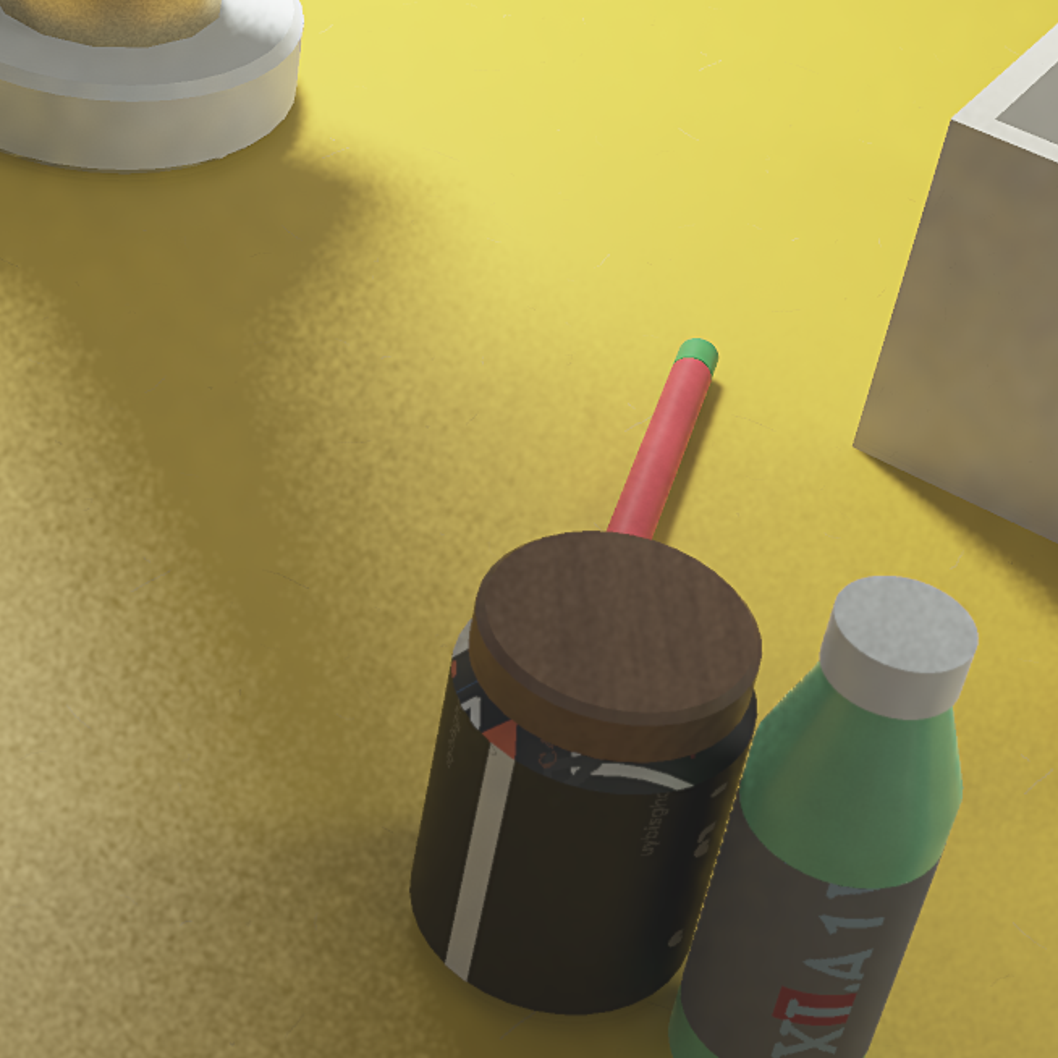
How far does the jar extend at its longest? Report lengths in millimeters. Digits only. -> 113
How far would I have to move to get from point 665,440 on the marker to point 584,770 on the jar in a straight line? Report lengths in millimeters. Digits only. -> 235
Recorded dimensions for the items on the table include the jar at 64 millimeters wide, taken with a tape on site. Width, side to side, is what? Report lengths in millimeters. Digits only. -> 64
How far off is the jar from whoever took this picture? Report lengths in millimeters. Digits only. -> 509
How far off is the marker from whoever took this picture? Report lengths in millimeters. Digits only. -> 715
